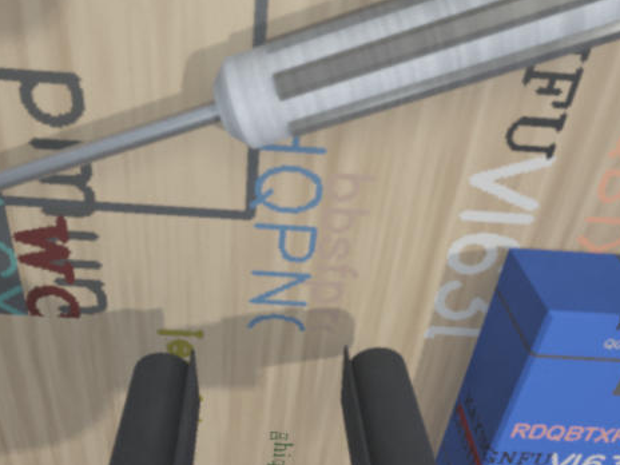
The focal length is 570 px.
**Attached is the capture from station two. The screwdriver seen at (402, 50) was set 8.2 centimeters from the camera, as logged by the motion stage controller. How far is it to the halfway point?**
4.1 centimeters.

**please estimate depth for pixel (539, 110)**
Around 10.5 centimeters.

